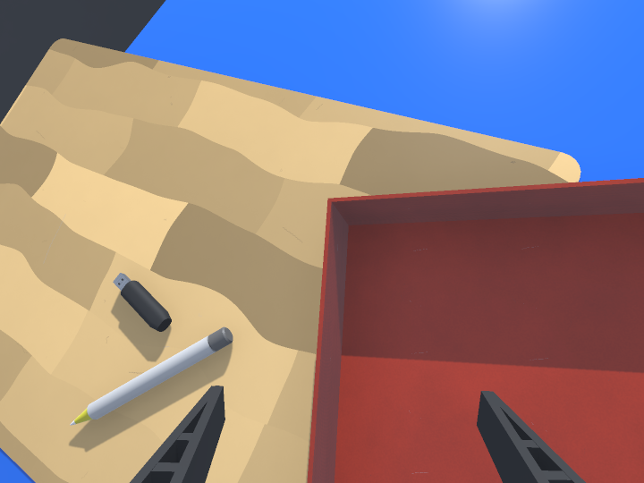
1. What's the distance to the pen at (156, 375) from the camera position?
25.1 centimeters
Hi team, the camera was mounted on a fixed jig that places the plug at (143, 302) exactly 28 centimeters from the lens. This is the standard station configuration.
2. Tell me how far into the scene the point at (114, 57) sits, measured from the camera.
39 centimeters
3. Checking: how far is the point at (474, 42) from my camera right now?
27.8 centimeters
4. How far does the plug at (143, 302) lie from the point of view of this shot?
28 centimeters
